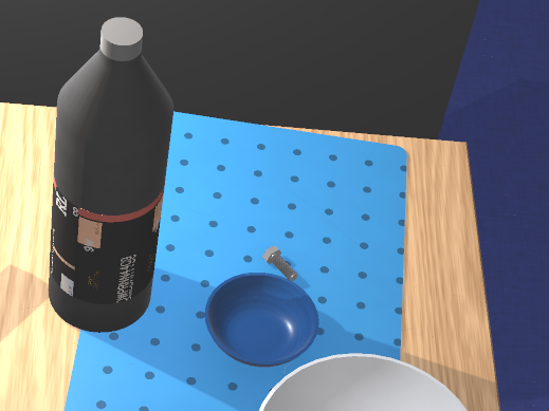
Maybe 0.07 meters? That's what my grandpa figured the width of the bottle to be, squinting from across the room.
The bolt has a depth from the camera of 1.43 meters.
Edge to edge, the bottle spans 0.08 meters.
